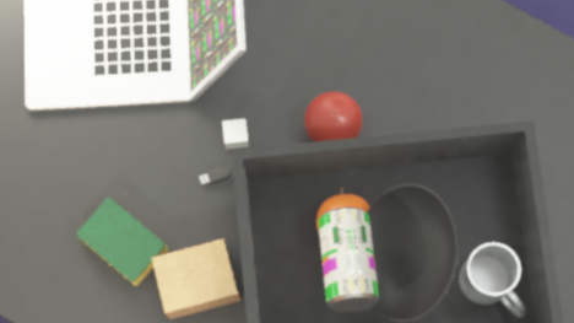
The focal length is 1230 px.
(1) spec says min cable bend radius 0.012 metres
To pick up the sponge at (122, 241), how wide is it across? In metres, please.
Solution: 0.07 metres.
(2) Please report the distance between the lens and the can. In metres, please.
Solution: 1.54 metres.
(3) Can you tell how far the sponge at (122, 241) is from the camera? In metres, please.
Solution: 1.67 metres.
